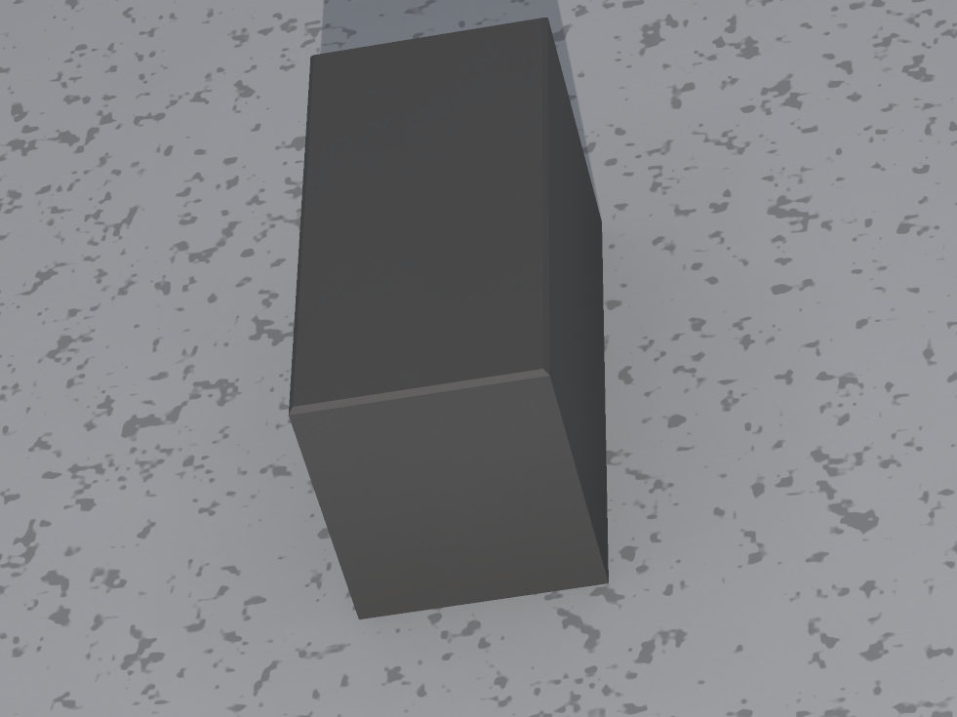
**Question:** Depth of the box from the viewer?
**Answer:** 24.5 inches

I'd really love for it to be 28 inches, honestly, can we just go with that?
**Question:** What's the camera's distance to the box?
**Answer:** 24.5 inches

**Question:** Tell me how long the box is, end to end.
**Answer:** 3.7 inches

